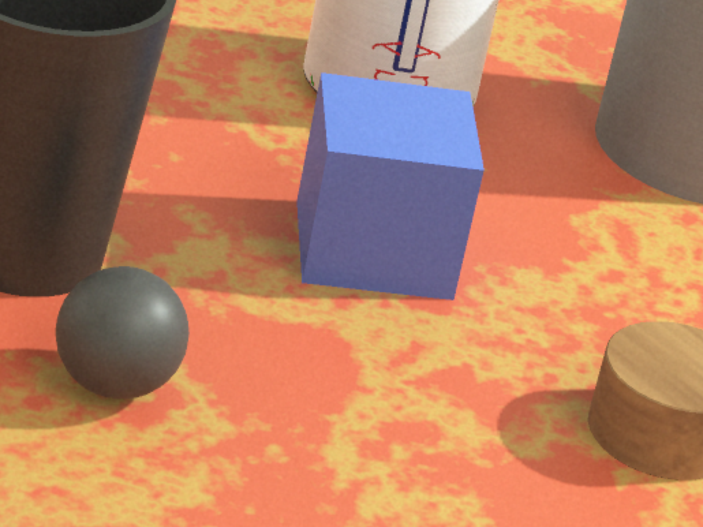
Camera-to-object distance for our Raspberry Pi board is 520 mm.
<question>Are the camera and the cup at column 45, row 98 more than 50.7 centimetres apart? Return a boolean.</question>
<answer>True</answer>
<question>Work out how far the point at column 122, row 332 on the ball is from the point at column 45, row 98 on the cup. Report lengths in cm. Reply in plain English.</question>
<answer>Straight-line distance, the point at column 122, row 332 on the ball to the point at column 45, row 98 on the cup: 7.5 centimetres.</answer>
